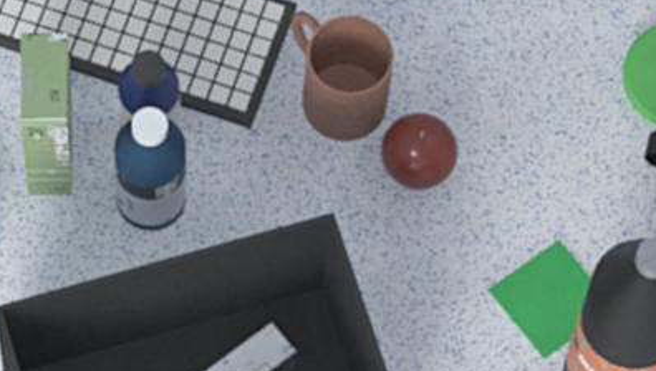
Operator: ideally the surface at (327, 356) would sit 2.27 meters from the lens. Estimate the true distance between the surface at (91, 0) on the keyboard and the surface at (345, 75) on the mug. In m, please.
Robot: 0.24 meters
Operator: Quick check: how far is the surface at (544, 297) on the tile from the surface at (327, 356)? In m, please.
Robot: 0.2 meters
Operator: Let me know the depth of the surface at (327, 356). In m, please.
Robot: 3.02 meters
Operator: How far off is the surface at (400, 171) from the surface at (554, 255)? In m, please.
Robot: 0.16 meters
